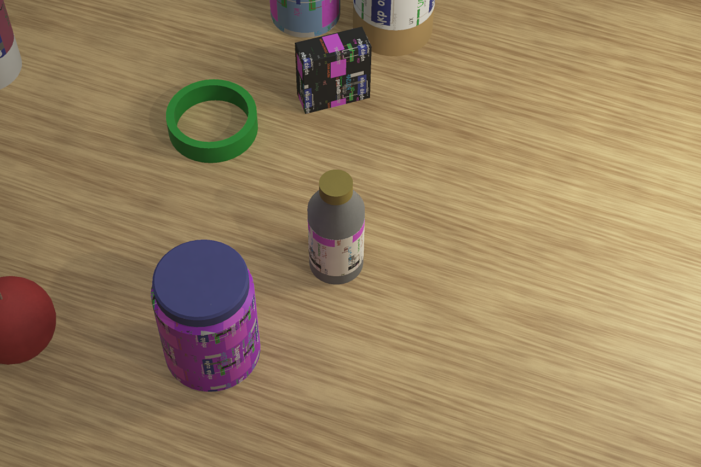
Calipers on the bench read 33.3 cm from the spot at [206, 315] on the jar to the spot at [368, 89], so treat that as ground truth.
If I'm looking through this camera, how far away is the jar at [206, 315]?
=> approx. 85.4 cm
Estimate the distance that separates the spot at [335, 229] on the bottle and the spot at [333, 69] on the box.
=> approx. 19.1 cm
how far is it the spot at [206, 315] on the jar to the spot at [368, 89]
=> 33.3 cm
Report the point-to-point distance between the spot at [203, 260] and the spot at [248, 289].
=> approx. 3.9 cm
